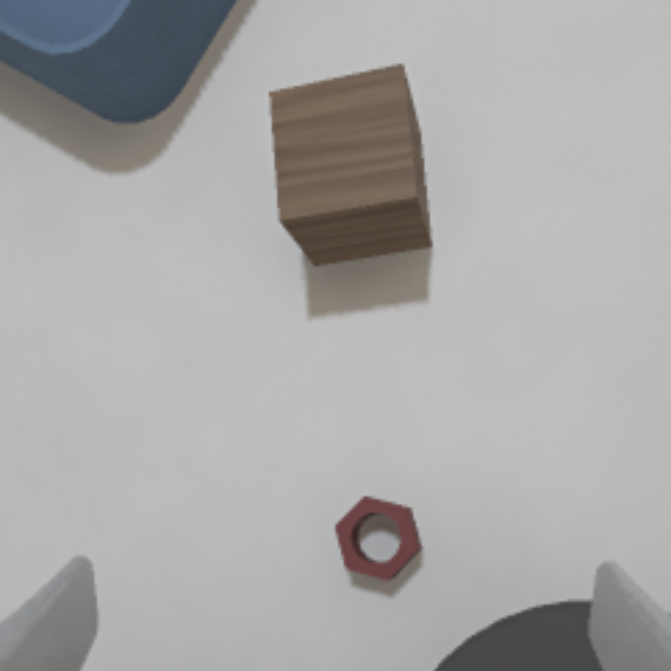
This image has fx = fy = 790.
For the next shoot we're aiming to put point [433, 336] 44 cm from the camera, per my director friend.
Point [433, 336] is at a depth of 21.4 cm.
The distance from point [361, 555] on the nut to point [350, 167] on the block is 9.6 cm.
